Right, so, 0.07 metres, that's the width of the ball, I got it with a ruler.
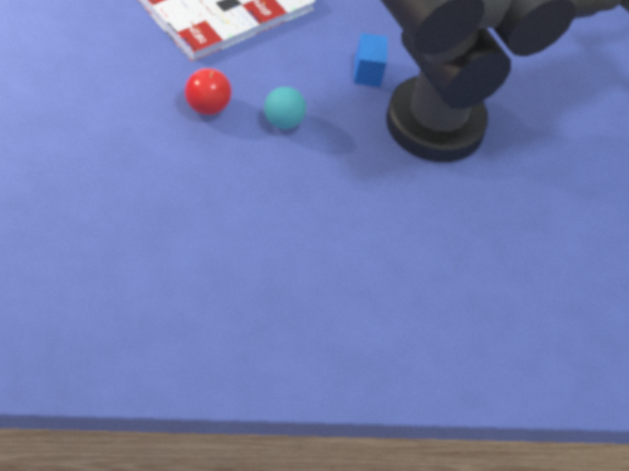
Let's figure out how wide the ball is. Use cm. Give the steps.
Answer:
Physical size ≈ 7.0 cm, as given
So the width is 7.0 cm.
